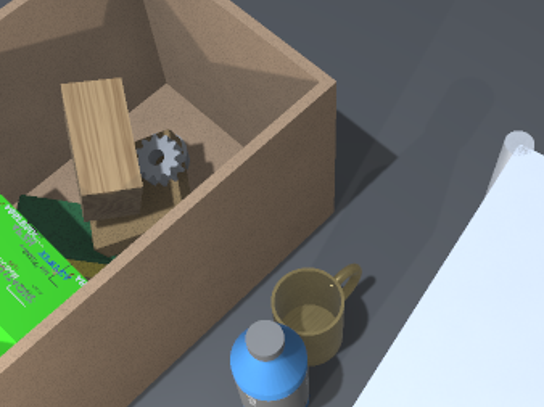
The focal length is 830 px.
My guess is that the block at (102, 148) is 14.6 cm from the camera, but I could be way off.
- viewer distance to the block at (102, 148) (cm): 70.3
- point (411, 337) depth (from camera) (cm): 22.6
